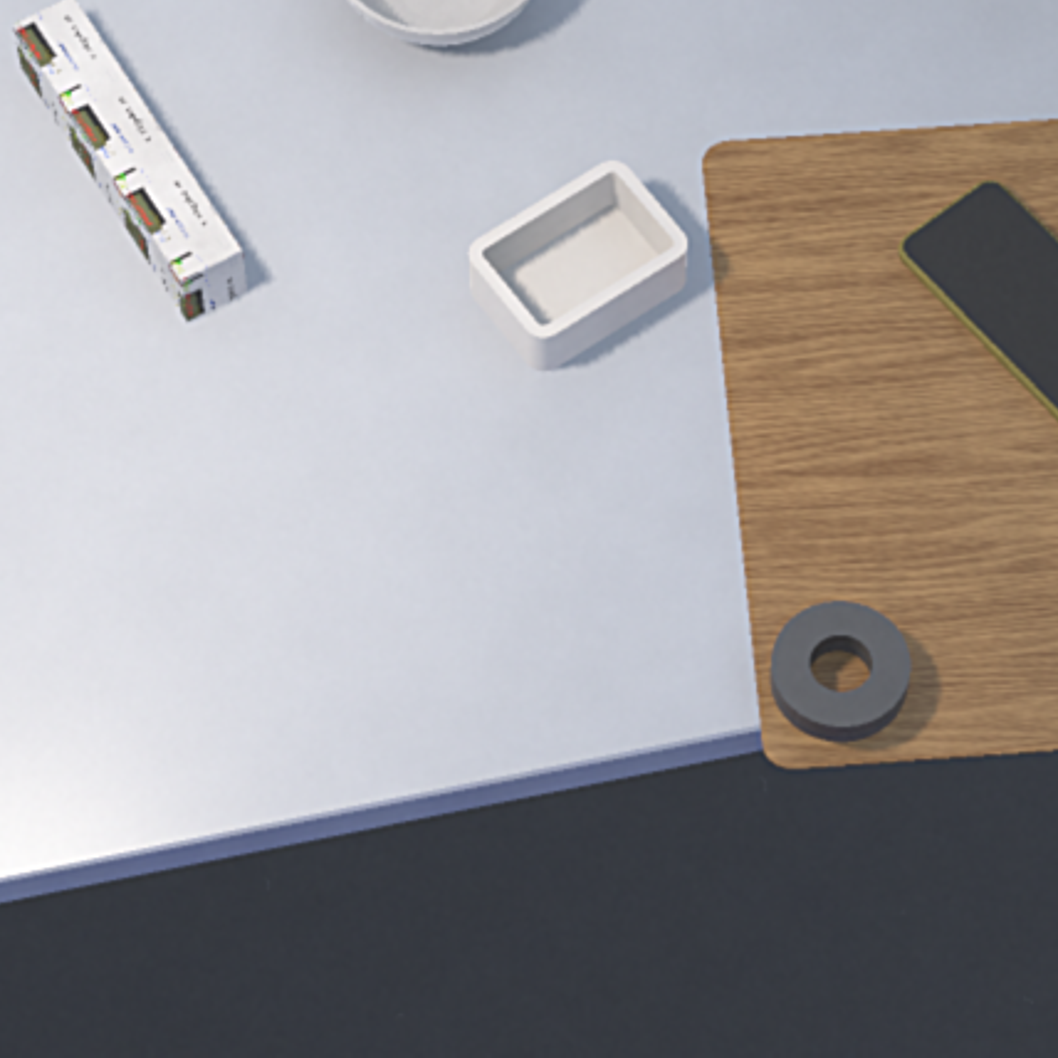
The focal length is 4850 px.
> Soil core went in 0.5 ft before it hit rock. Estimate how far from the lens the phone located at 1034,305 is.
about 8.4 ft
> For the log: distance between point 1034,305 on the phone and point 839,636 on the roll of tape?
about 0.7 ft
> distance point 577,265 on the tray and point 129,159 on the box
about 0.8 ft
